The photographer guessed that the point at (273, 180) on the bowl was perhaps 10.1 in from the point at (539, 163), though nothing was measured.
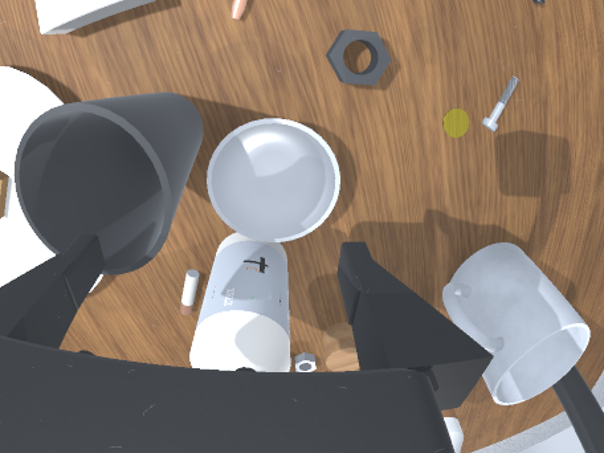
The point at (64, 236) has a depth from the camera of 5.1 in.
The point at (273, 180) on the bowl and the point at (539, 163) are 8.6 in apart.
